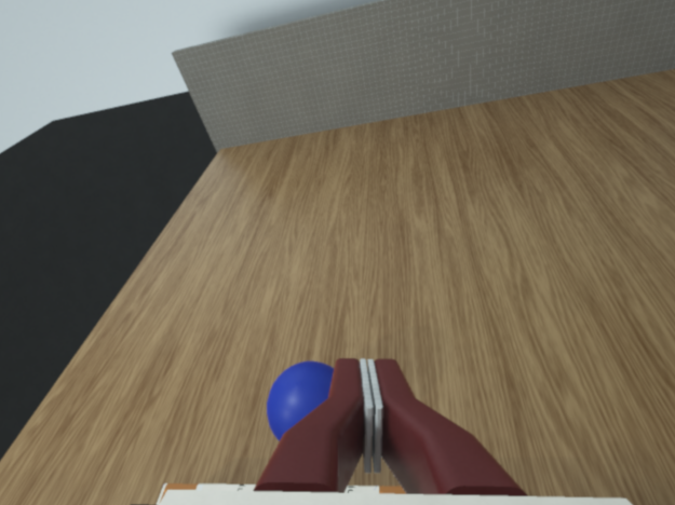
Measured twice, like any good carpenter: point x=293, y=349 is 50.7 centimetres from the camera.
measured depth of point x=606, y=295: 46.5 centimetres.
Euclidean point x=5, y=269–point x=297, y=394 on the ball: 348.4 centimetres.
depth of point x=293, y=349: 50.7 centimetres.
